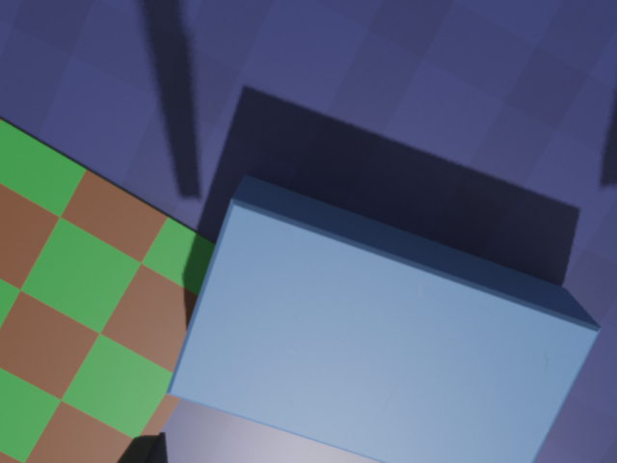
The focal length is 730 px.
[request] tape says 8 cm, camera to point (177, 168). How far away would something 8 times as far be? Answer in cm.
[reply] 64
